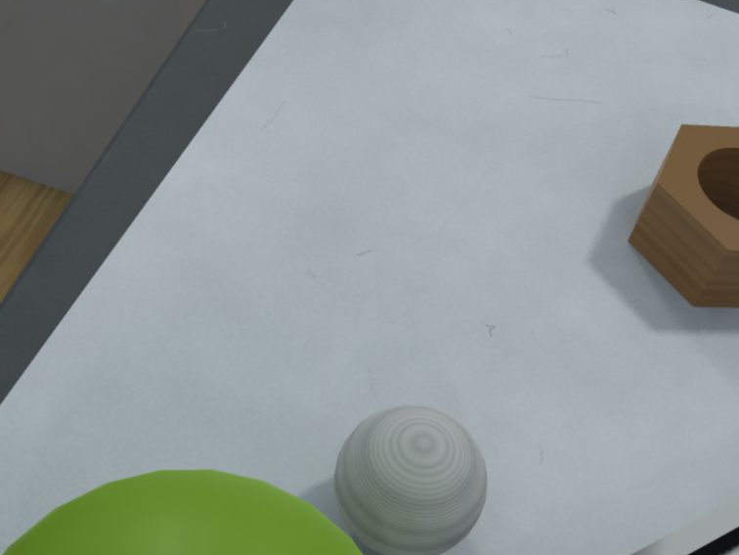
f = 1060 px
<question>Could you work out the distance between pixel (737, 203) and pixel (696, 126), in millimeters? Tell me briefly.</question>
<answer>Estimated: 24 mm.</answer>
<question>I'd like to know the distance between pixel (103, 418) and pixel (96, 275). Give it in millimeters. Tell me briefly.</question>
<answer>Roughly 35 mm.</answer>
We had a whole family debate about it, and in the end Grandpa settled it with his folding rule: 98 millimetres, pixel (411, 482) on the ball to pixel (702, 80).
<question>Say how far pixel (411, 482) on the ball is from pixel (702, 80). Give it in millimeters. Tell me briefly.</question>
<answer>Straight line: 98 mm.</answer>
